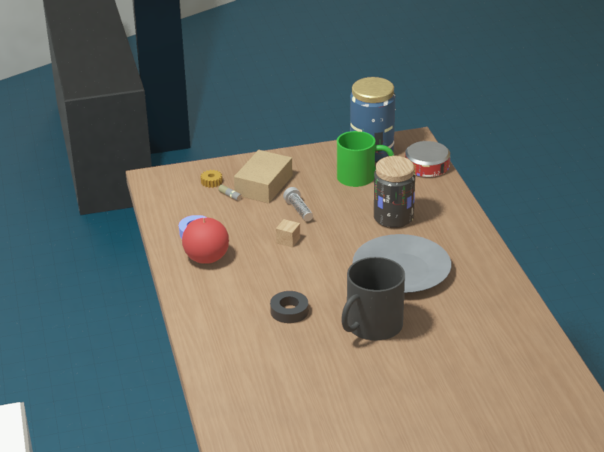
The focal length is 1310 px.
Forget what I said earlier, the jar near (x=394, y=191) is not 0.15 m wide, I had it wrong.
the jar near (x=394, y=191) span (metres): 0.13
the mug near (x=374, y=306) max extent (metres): 0.13
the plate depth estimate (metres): 2.28
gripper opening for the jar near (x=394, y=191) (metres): 0.07
